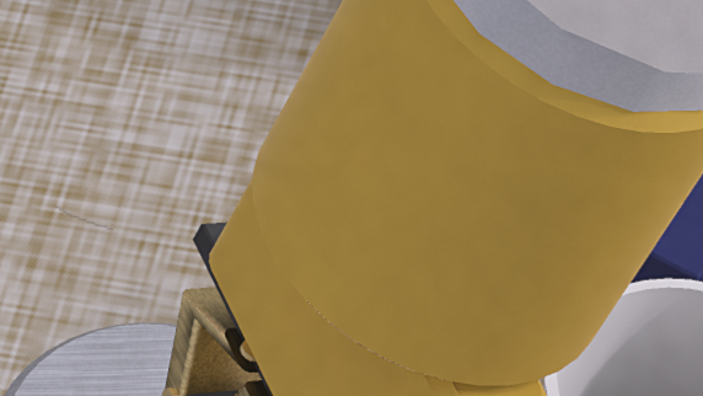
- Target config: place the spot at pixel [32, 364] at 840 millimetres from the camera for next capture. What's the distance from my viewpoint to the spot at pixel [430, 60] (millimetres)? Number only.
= 789
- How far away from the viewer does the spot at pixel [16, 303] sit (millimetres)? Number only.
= 1238
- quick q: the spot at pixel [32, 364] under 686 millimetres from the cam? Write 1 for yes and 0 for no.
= 0
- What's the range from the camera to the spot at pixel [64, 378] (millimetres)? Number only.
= 1075
